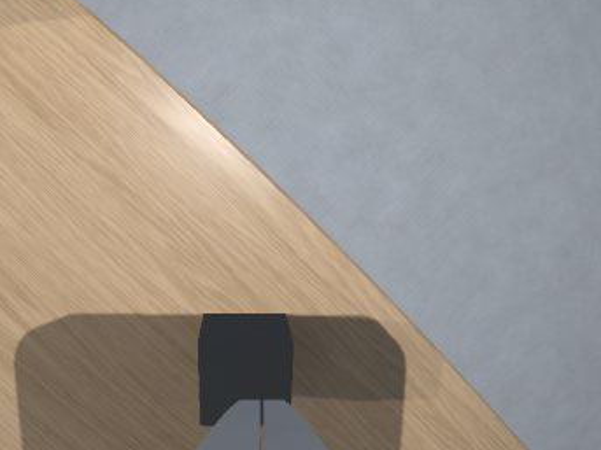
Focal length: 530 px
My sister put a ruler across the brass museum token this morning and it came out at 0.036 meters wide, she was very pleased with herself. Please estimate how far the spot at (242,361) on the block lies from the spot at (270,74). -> 0.814 meters
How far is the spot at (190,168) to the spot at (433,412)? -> 0.207 meters
